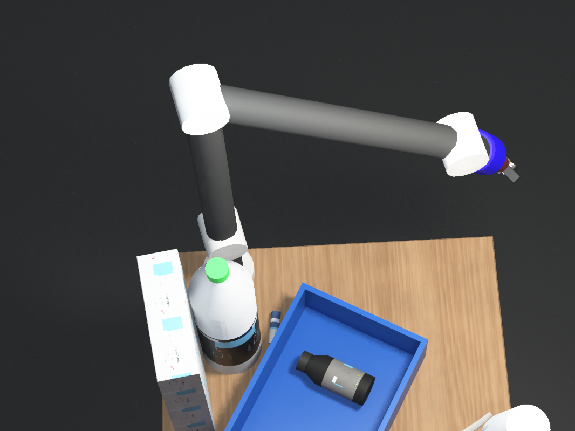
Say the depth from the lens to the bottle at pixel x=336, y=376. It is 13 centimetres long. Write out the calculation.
Actual size = 13.0 cm, as given
Opposite edges: (299, 359), (369, 392)
Size in pixels = √((369 - 299)² + (392 - 359)²) = 77 px
Focal length ≈ 1510 px
Distance = focal length · actual size / size in pixels = 1510 · 13.0 / 77 = 254.9 cm
